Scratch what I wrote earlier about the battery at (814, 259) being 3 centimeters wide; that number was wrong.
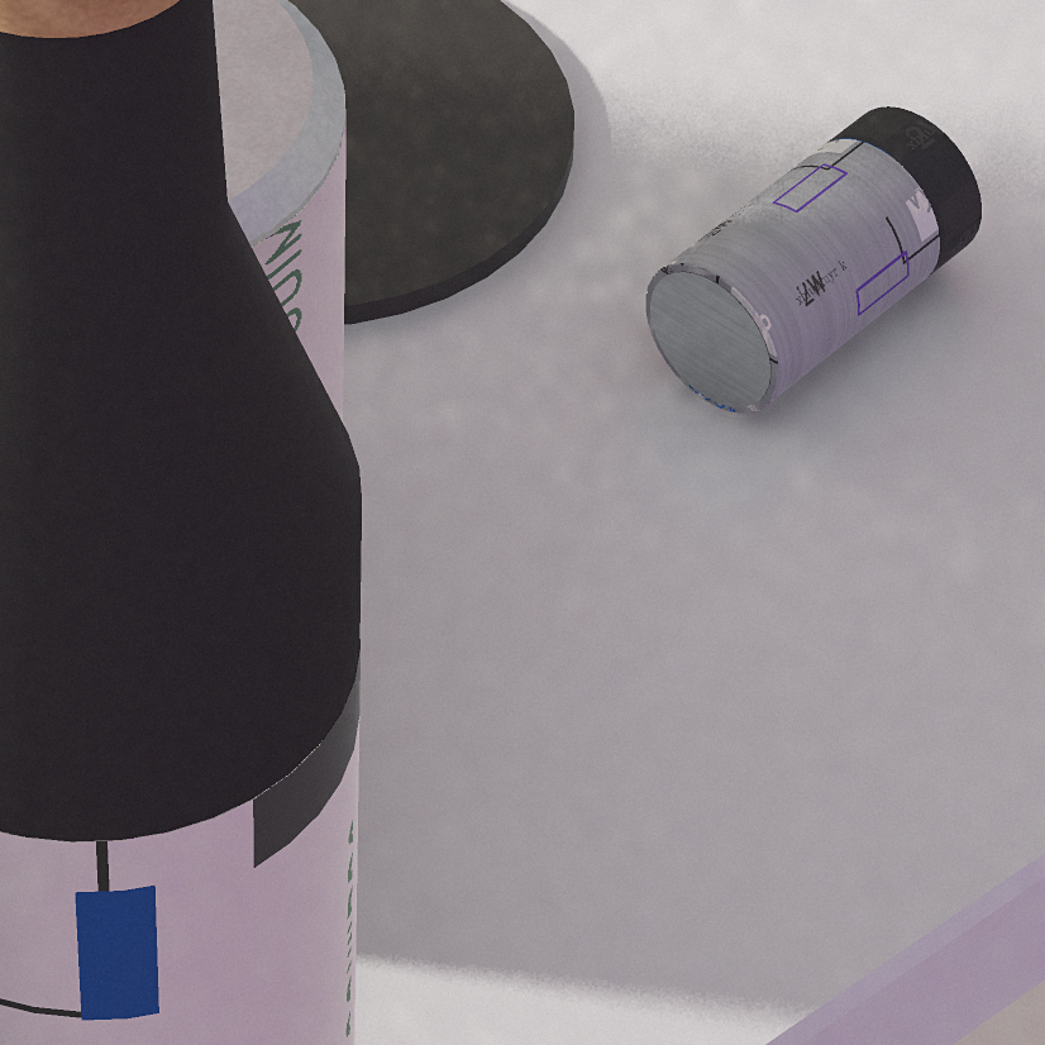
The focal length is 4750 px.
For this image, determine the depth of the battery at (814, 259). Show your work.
Actual span ≈ 2.5 cm
Edges: (763, 191), (865, 325)
Span in pixels = √((865 − 763)² + (325 − 191)²) = 168 px
Distance from the camera = focal length × actual span ÷ span in pixels = 4750 × 2.5 ÷ 168 = 70.7 cm
